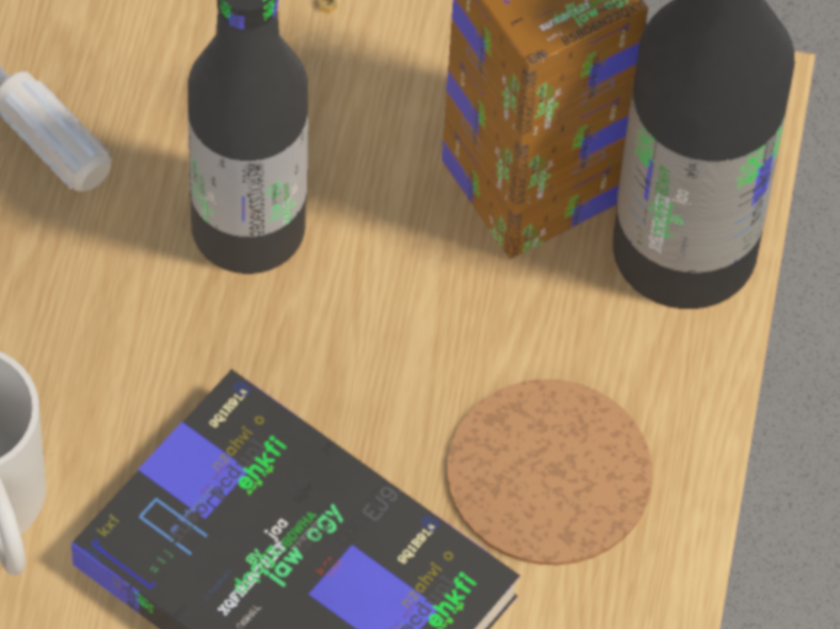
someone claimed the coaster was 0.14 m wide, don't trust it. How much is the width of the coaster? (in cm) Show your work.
Distance from the camera ≈ 231.2 cm
Edge pixels: (448, 472), (651, 472)
Size in pixels = 651 - 448 = 203 px
Focal length ≈ 4580 px
True size = distance from the camera * size in pixels / focal length = 231.2 * 203 / 4580 = 10.2 cm
